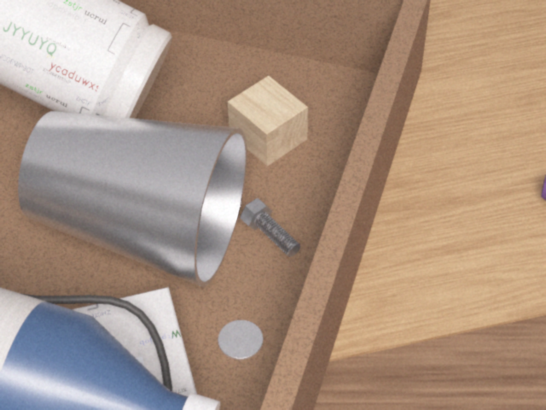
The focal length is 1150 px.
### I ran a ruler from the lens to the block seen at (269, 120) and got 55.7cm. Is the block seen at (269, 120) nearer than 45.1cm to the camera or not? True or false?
False.

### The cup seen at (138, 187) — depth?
48.3cm.

